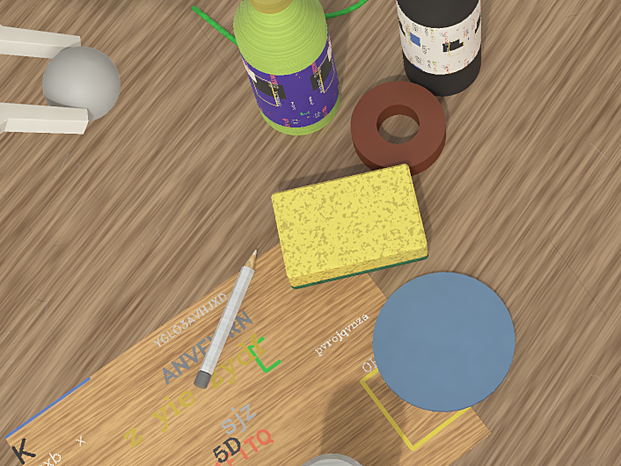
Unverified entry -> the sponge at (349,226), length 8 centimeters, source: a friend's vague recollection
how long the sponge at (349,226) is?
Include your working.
Depth ≈ 110.3 cm
Edges: (281, 242), (419, 210)
Apparent size = sqrt((419 - 281)^2 + (242 - 210)^2) = 142 px
Focal length ≈ 1540 px
Actual size = depth * apparent size / focal length = 110.3 * 142 / 1540 = 10.2 cm
